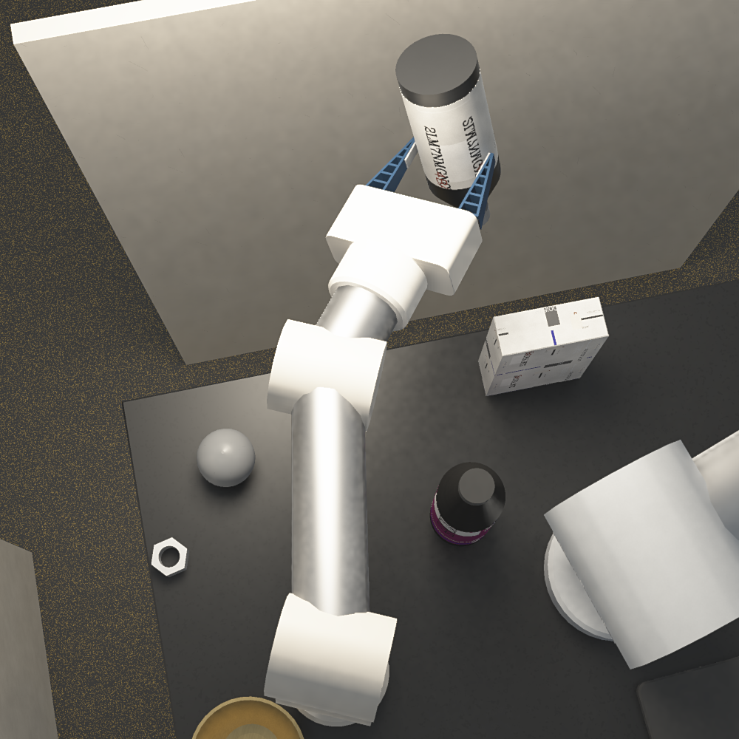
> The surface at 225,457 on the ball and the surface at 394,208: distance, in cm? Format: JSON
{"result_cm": 30.4}
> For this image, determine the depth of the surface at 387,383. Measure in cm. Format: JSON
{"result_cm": 128.9}
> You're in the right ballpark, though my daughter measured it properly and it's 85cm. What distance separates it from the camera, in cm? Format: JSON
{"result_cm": 85}
